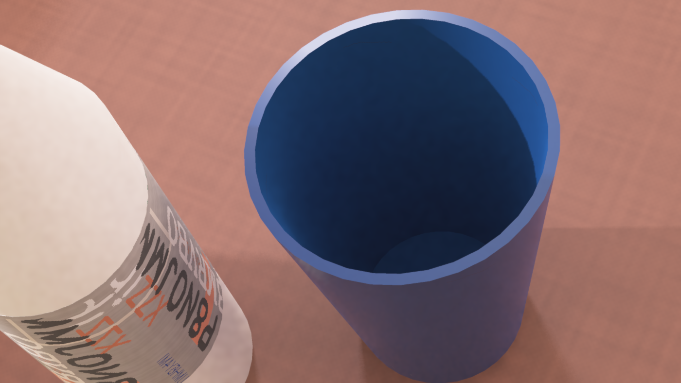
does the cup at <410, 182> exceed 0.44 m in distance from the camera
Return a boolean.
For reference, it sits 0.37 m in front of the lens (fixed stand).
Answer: false
